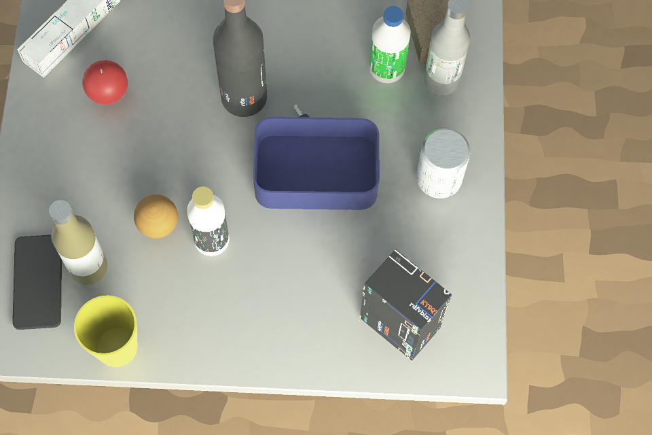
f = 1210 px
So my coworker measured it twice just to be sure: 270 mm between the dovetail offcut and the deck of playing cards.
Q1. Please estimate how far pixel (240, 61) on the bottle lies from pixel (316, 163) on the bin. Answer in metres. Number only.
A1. 0.23

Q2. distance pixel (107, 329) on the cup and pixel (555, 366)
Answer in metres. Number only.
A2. 1.05

